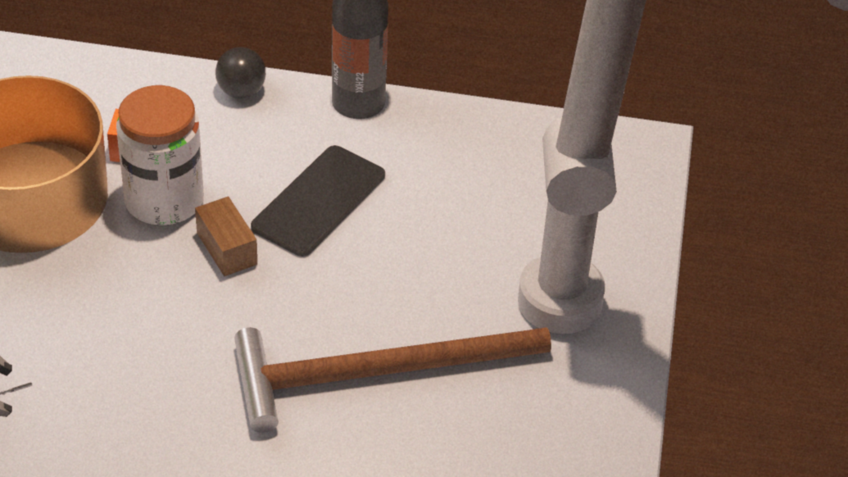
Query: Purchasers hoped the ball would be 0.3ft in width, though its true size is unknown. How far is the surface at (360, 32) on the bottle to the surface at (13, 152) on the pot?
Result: My estimate is 1.3ft.
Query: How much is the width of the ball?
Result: Somewhere near 0.2ft.
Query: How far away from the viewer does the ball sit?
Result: Approximately 6.7ft.
